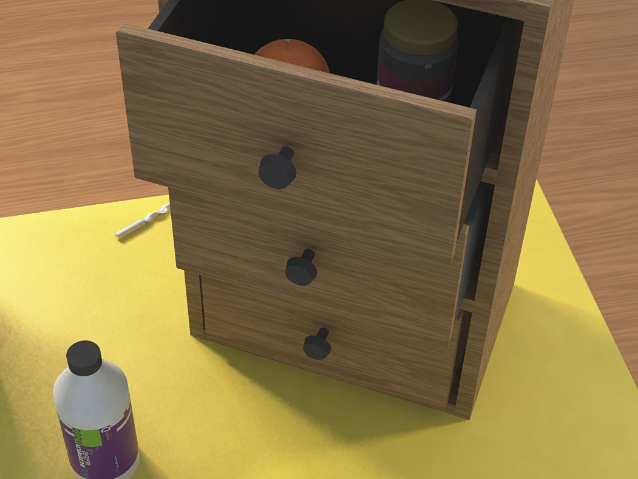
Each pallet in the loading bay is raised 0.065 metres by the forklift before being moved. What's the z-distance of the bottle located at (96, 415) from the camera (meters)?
1.079 metres
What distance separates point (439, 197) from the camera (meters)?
0.858 metres
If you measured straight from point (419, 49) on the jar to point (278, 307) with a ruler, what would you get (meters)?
0.354 metres
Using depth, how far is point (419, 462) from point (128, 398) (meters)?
0.297 metres
